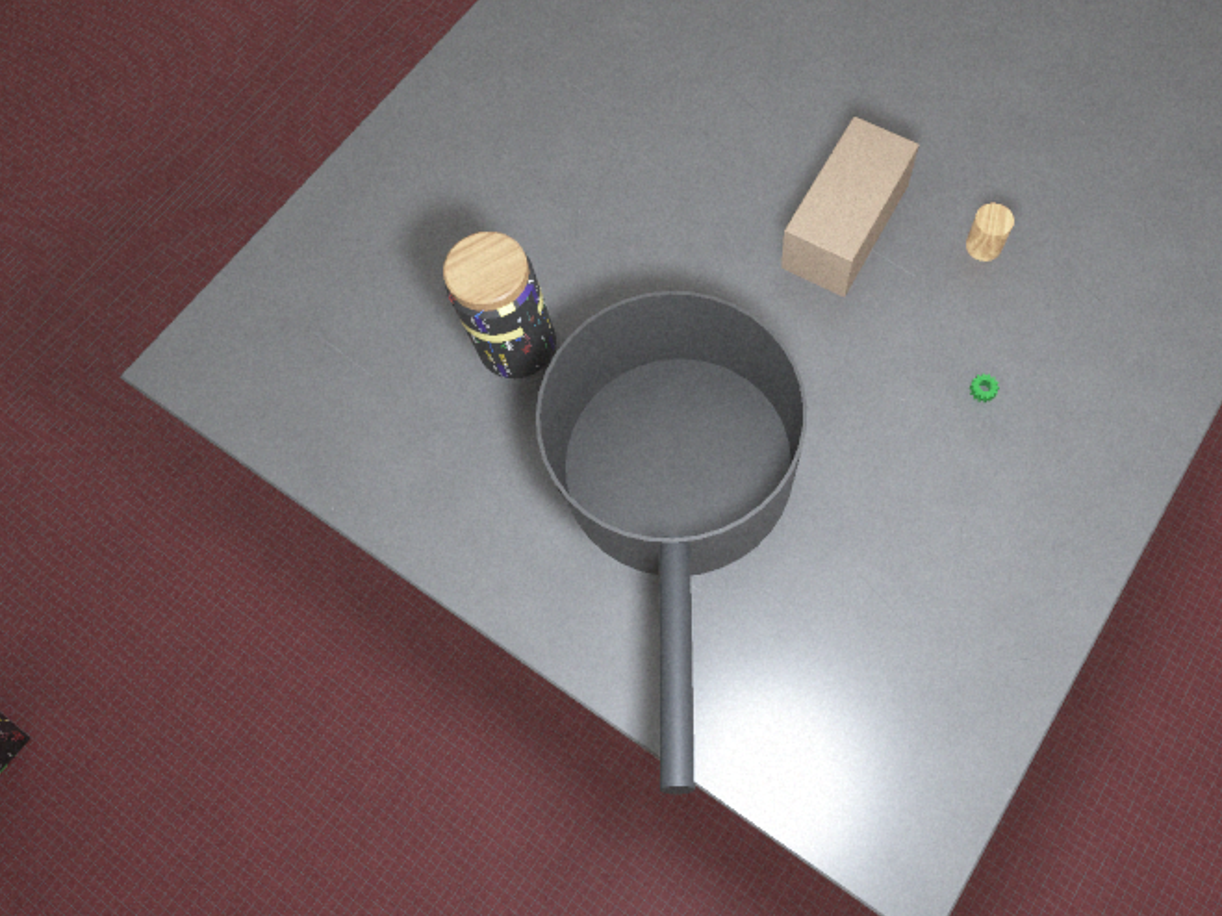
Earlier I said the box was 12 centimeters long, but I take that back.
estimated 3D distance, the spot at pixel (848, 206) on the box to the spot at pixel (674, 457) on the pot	26 centimeters
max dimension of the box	14.7 centimeters
